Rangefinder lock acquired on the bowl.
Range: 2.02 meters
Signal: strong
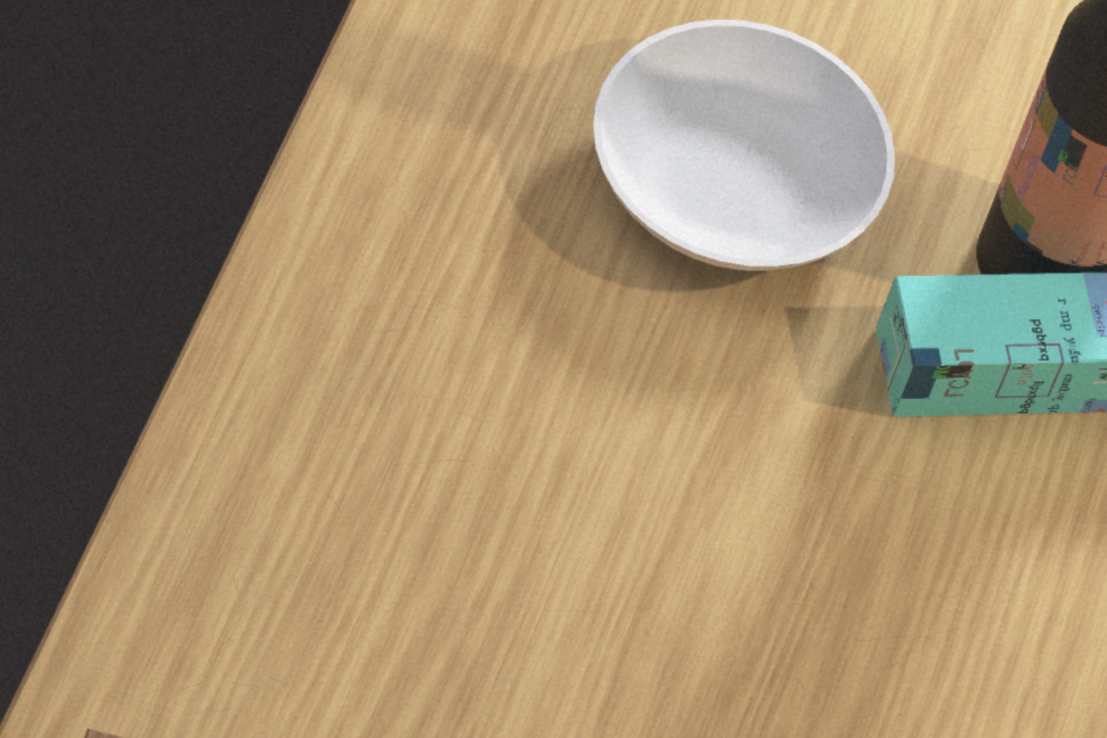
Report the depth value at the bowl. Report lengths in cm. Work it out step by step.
Depth = 202.0 cm (from the question)
So the depth is 202.0 cm.
